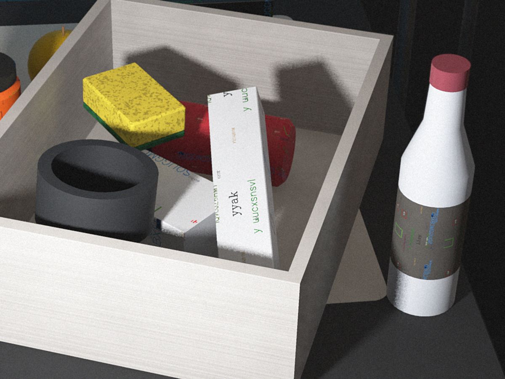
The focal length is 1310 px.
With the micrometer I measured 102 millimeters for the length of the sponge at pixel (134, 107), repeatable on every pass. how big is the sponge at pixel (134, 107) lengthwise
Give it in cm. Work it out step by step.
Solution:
Physical span ≈ 10.2 cm (from the question)
There's nothing to calculate: the length is 10.2 cm.
